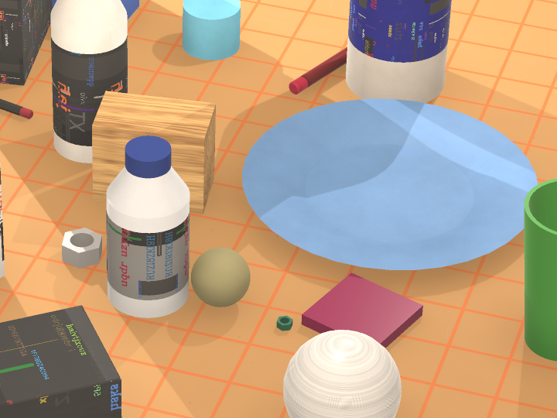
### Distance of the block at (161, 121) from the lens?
5.6 feet.

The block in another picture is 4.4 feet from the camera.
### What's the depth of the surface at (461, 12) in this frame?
6.4 feet.

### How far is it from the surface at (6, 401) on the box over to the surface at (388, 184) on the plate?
1.3 feet.

